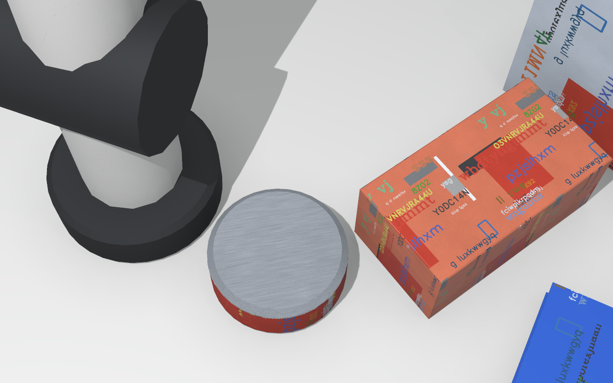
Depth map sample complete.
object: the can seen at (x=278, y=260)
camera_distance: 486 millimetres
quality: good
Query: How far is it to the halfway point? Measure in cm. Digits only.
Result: 24.3
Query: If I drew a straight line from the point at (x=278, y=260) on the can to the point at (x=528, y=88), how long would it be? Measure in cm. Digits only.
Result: 17.4
